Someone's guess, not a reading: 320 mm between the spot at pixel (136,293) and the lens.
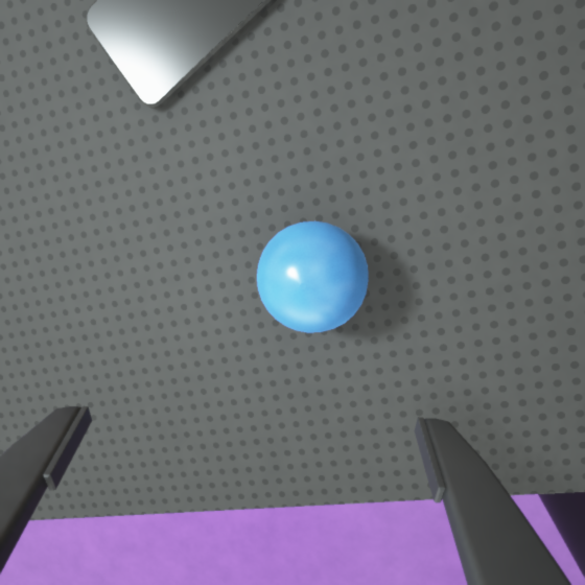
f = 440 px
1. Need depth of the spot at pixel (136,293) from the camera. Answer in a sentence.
The depth is 328 mm.
